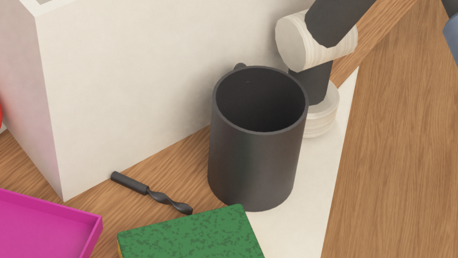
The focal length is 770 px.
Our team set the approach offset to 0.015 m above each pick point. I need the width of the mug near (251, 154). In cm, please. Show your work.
Distance from the camera ≈ 67.1 cm
Edges: (210, 130), (300, 147)
Apparent span = √((300 - 210)² + (147 - 130)²) = 92 px
Actual span = distance from the camera × apparent span / focal length = 67.1 × 92 / 770 = 8.0 cm
